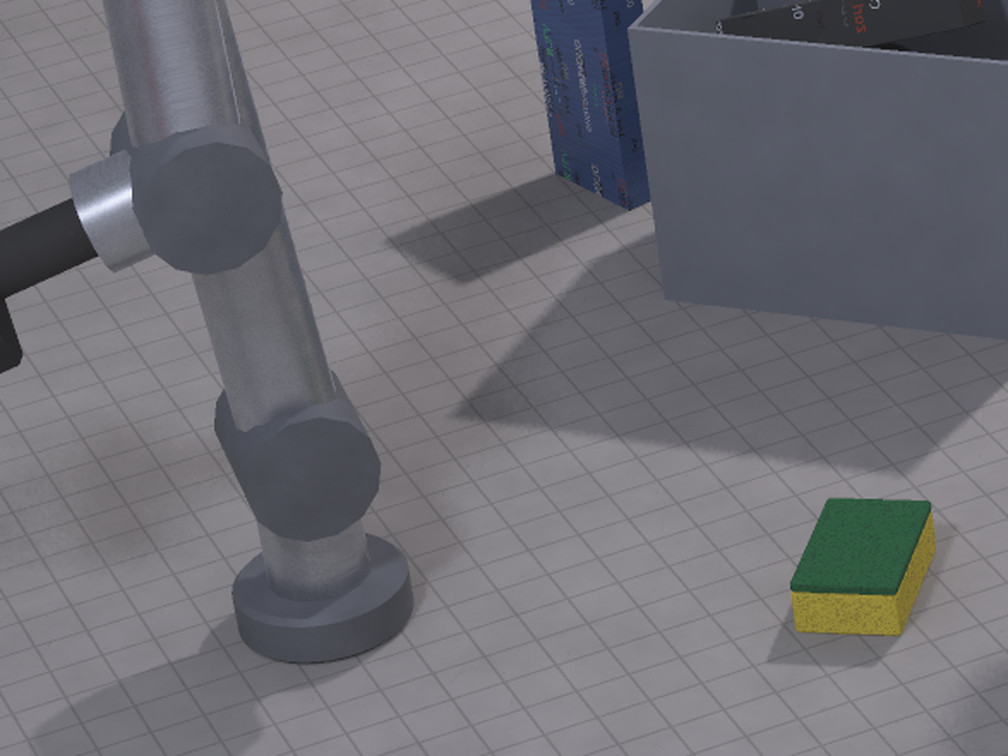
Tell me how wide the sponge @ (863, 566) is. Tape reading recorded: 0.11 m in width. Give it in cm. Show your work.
Physical size: about 11.0 cm (as stated)
No estimate is needed, so the answer is 11.0 cm.
